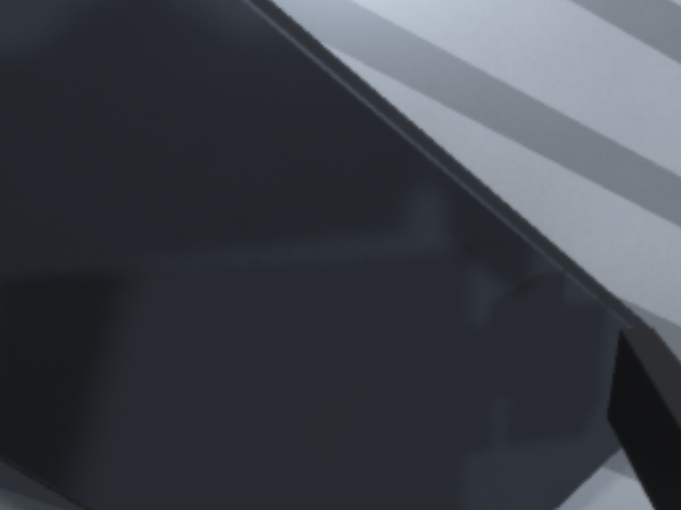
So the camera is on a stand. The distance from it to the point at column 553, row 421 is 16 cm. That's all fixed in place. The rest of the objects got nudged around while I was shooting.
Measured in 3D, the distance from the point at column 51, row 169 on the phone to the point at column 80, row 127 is 0.7 cm.
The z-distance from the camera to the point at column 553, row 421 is 16 cm.
